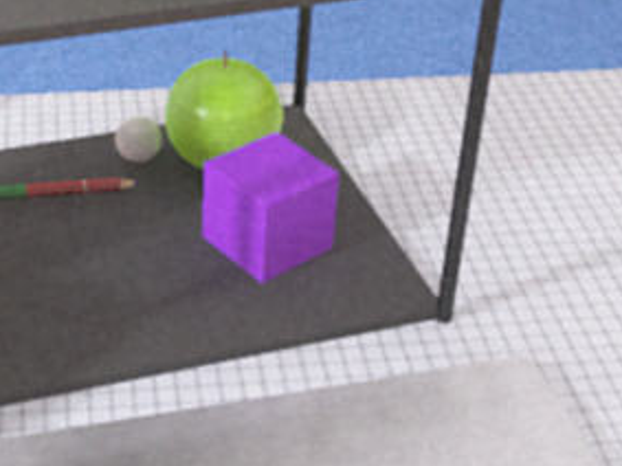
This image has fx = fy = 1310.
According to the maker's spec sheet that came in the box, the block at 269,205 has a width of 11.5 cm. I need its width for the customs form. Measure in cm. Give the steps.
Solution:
Physical size = 11.5 cm (your figure)
No estimate is needed, so the answer is 11.5 cm.
